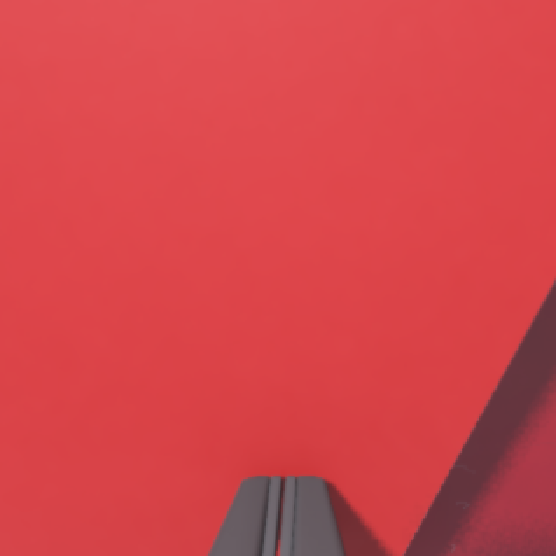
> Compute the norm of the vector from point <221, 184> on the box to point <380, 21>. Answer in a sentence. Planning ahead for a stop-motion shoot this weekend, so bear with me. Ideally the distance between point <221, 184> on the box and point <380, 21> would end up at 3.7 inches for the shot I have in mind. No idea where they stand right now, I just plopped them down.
A straight line from point <221, 184> on the box to point <380, 21> would be 1.1 inches long.
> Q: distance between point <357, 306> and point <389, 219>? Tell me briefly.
Point <357, 306> and point <389, 219> are 0.6 inches apart.
